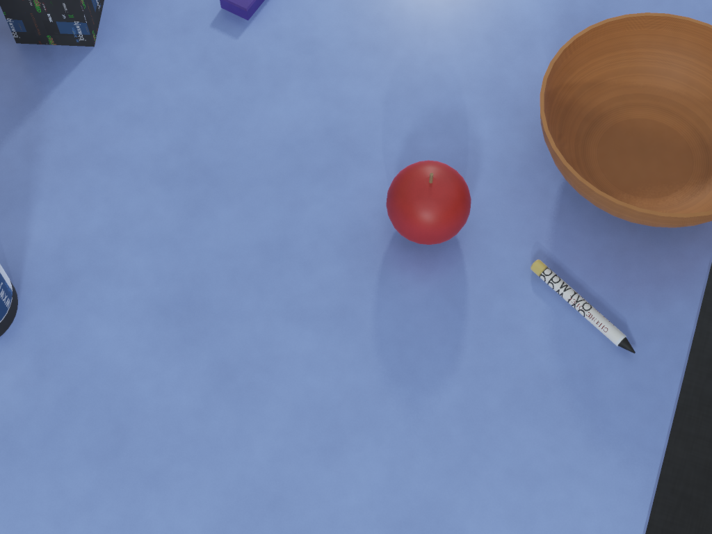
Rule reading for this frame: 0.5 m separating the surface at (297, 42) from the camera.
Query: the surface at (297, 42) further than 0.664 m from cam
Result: no
